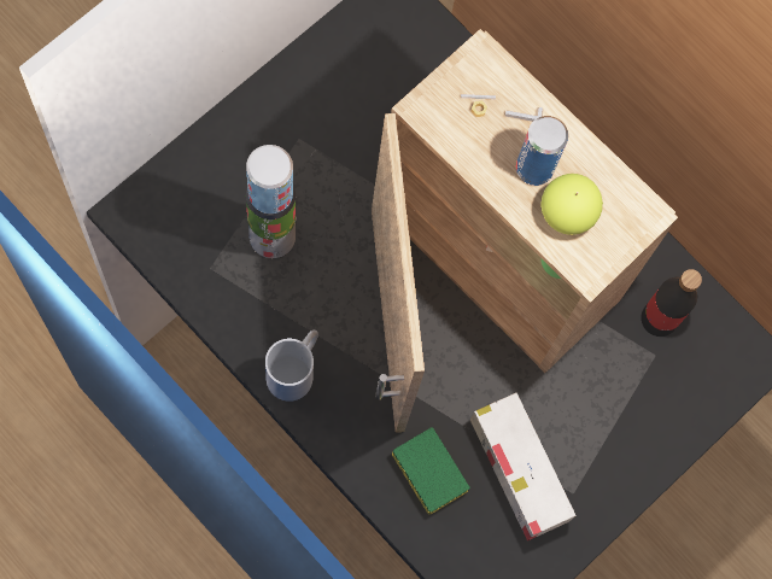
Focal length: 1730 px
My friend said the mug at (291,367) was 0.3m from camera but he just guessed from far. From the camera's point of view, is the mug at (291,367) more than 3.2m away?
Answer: no
